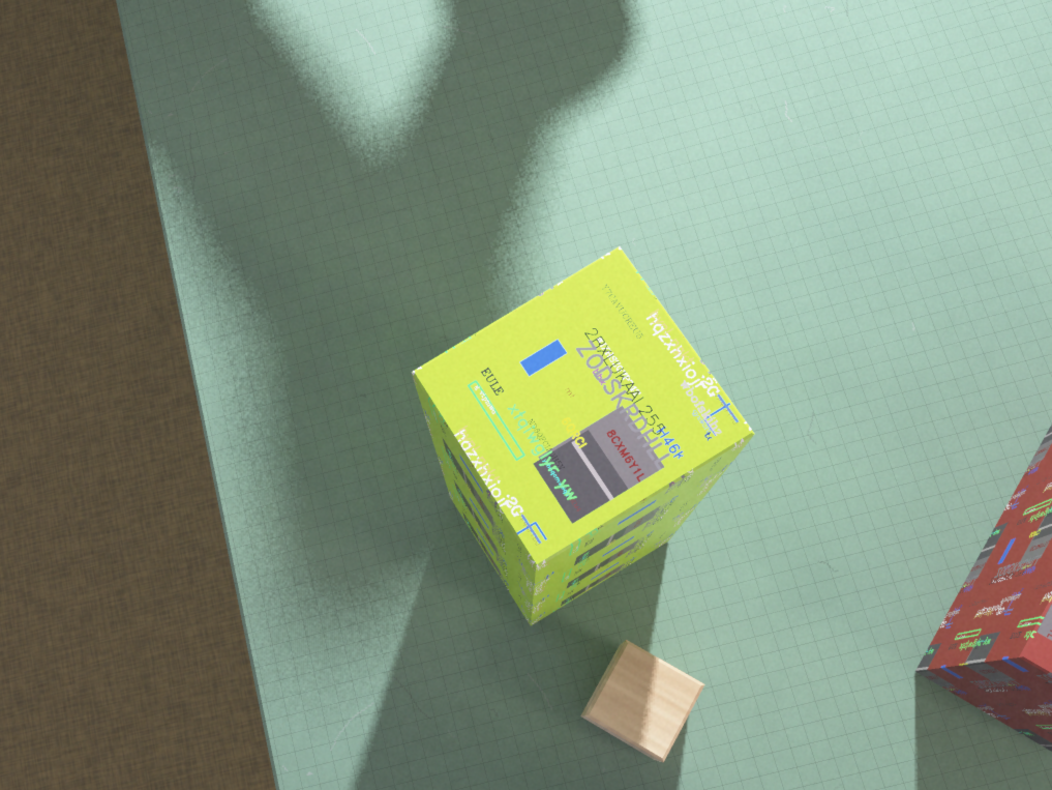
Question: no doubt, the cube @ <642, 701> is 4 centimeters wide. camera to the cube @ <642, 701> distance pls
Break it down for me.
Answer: True size ≈ 4.0 cm (your figure)
Edges: (602, 678), (683, 724)
Size in the image = √((683 − 602)² + (724 − 678)²) = 93 px
Focal length ≈ 1130 px
Depth = focal length × true size / size in the image = 1130 × 4.0 / 93 = 48.6 cm
